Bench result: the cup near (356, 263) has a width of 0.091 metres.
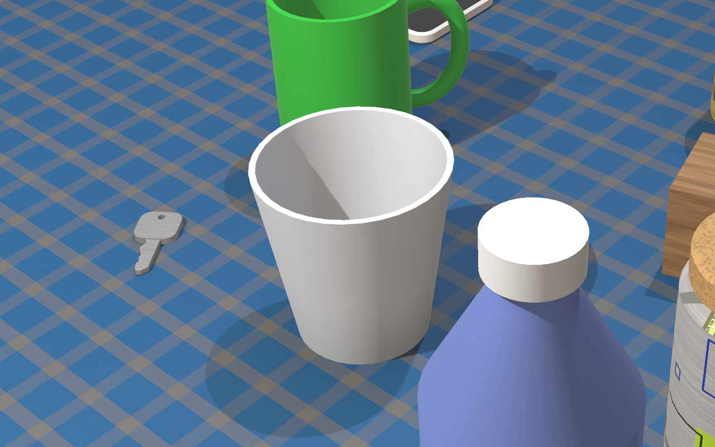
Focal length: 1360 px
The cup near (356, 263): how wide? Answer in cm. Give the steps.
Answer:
Actual span ≈ 9.1 cm (from the question)
No estimate is needed, so the answer is 9.1 cm.
